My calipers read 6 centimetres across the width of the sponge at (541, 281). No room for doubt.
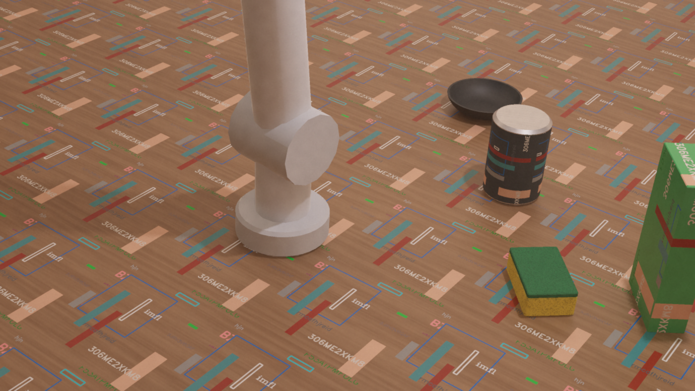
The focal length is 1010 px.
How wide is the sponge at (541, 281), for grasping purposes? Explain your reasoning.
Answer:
Physical span = 6.0 cm (from the question)
So the width is 6.0 cm.
